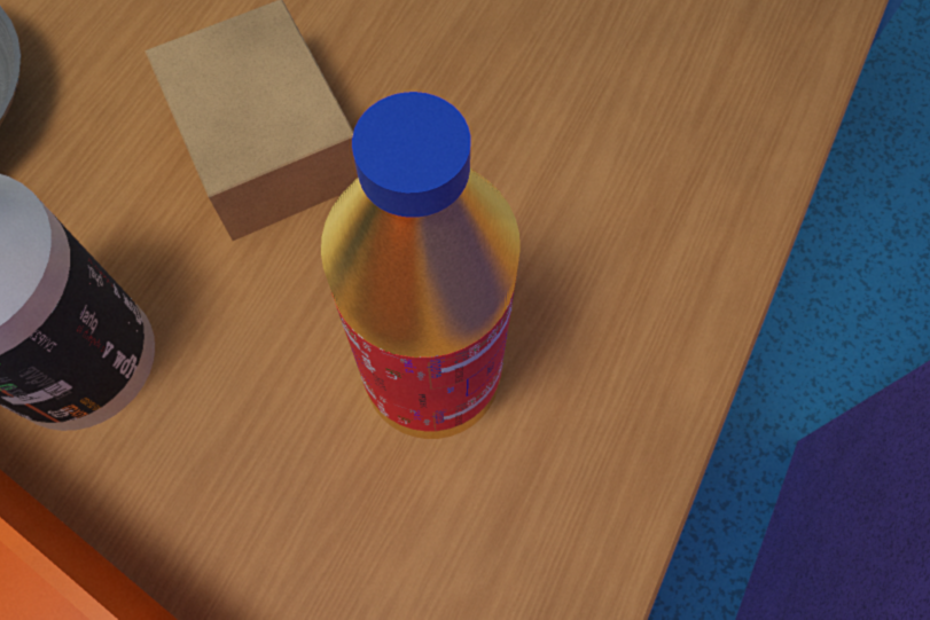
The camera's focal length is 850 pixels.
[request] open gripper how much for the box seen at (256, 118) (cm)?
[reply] 7.1 centimeters
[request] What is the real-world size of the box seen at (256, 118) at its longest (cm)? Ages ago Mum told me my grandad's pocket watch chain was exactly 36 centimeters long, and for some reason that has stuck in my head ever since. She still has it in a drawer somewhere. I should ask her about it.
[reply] 10 centimeters
